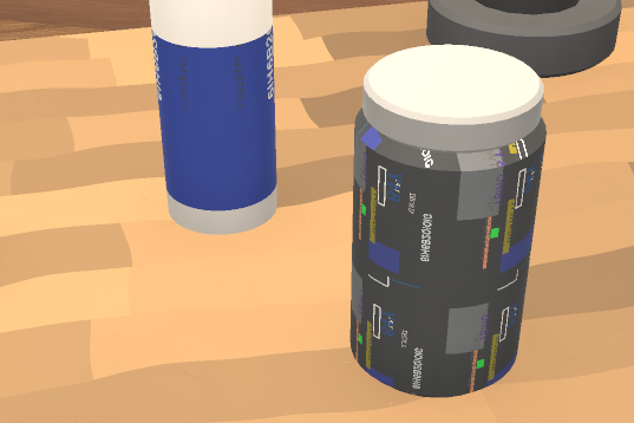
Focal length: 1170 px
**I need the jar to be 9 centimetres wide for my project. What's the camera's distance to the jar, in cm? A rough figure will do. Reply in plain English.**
The depth of the jar is 46 centimetres.

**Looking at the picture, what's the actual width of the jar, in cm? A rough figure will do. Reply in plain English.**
The span of the jar from edge to edge is 7 centimetres.

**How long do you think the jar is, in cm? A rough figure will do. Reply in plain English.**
The longest visible dimension of the jar is 15 centimetres.

